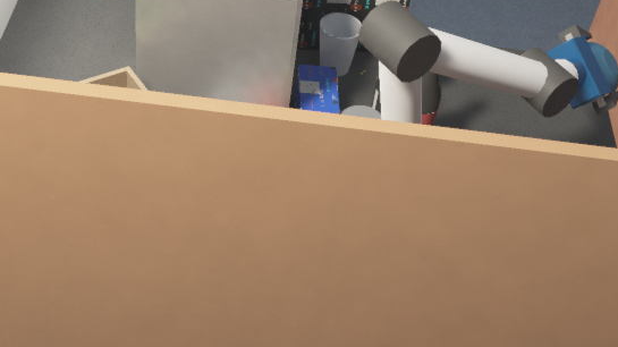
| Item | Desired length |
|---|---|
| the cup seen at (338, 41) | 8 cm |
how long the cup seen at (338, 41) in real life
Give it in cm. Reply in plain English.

Around 10 cm, longest side.

